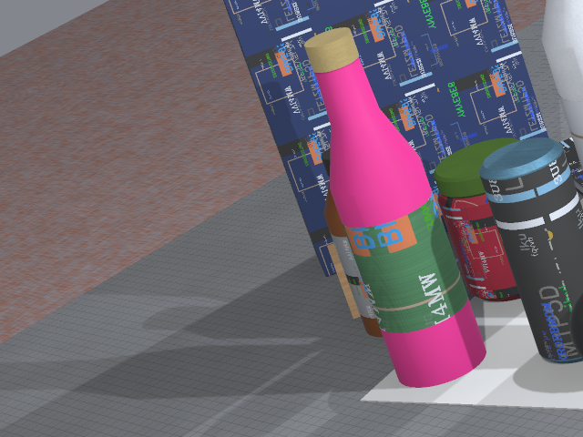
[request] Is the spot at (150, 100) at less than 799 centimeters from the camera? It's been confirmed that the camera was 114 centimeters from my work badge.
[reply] Yes.
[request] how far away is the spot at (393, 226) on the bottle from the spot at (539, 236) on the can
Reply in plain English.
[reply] Straight line: 9 centimeters.
